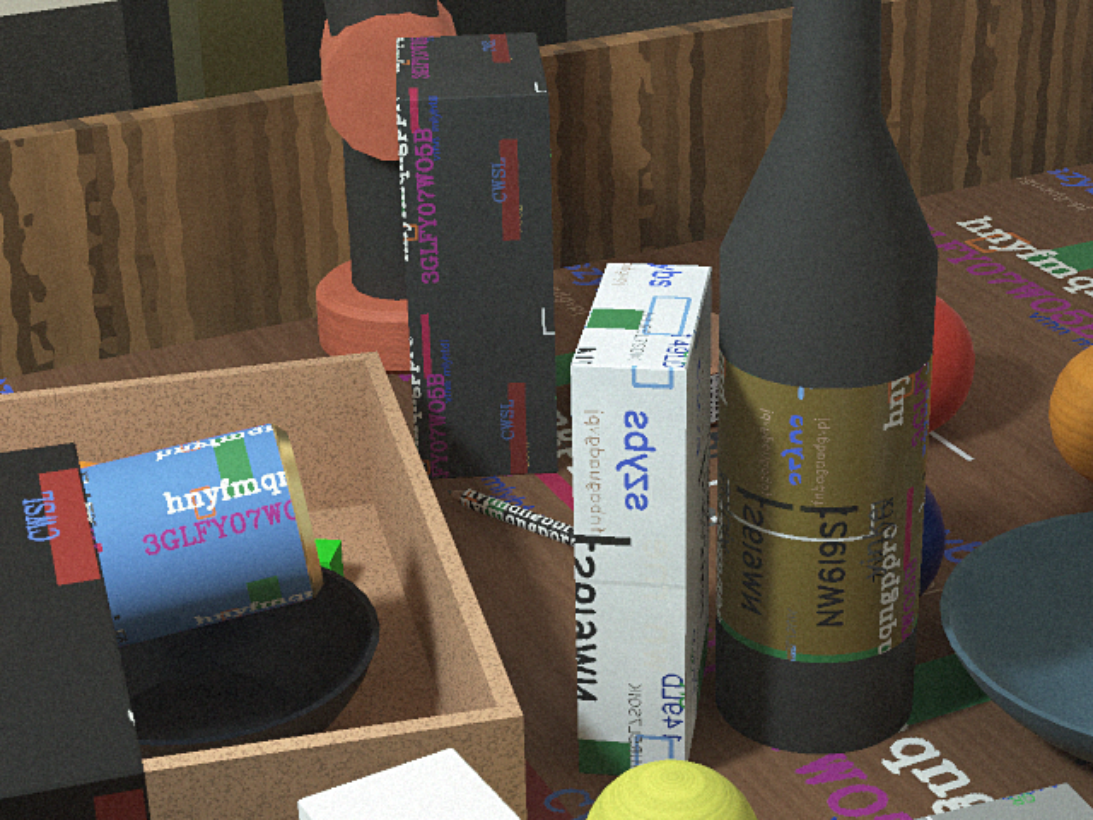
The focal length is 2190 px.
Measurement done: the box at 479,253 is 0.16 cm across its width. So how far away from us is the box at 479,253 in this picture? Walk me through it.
0.16 cm can't be right, so I'll go by the picture.
Physical size ≈ 6.5 cm
Edges: (406, 258), (552, 252)
Apparent size = √((552 - 406)² + (258 - 252)²) = 146 px
Depth = focal length · physical size / apparent size = 2190 · 6.5 / 146 = 97.5 cm
